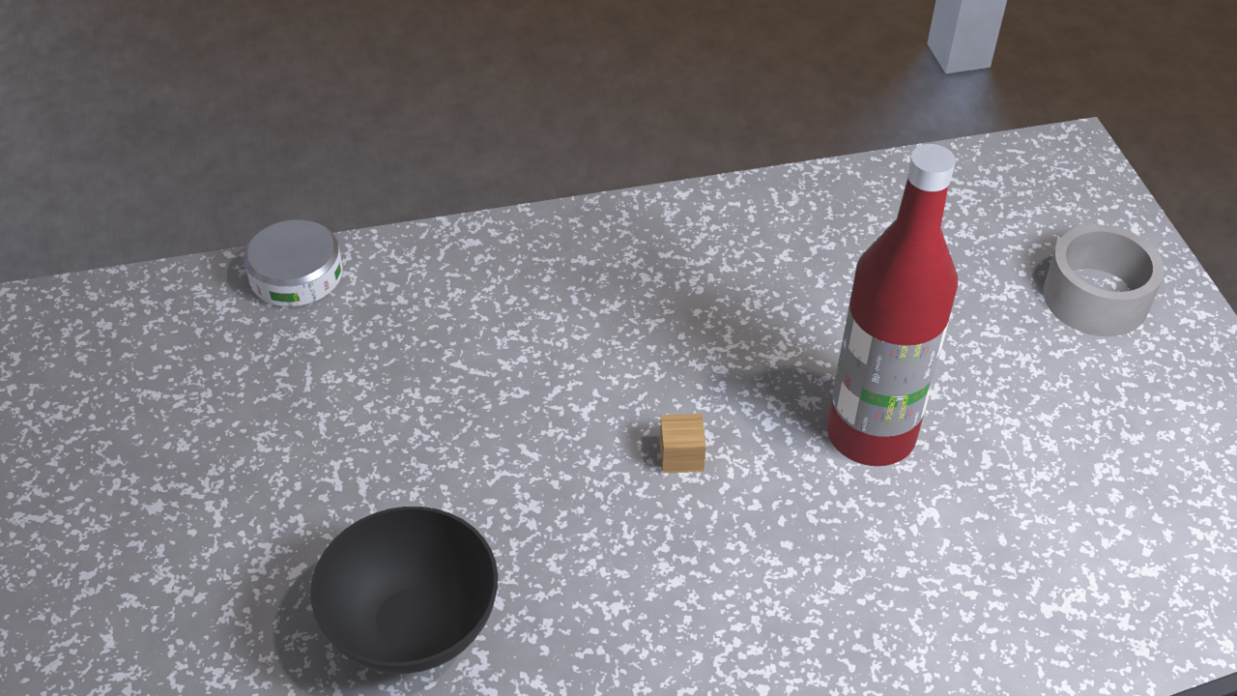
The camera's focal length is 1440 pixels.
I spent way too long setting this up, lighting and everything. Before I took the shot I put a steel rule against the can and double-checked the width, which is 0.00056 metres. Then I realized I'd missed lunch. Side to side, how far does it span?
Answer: It looks closer to 0.082 metres, so I'd double-check that 0.00056 metres.
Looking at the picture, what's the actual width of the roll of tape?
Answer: 0.092 metres
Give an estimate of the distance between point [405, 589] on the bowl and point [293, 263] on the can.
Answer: 0.346 metres
